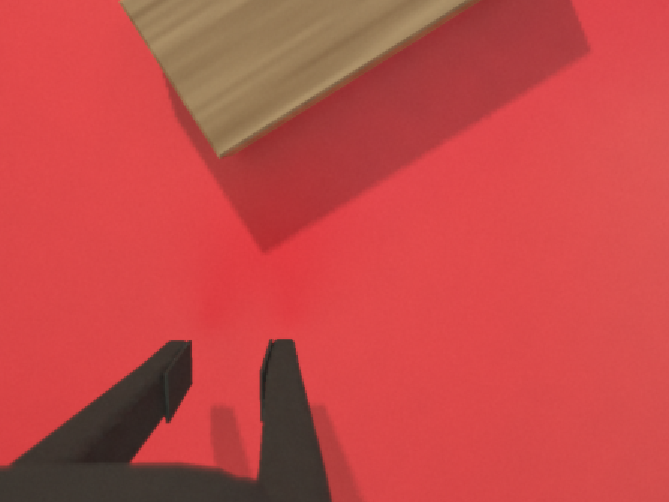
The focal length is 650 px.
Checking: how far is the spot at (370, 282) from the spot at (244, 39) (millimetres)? 79
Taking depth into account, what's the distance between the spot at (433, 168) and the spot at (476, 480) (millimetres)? 98
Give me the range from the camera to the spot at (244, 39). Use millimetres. 157
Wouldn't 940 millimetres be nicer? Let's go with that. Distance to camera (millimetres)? 157
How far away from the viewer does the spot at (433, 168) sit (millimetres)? 189
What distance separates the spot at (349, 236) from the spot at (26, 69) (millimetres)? 103
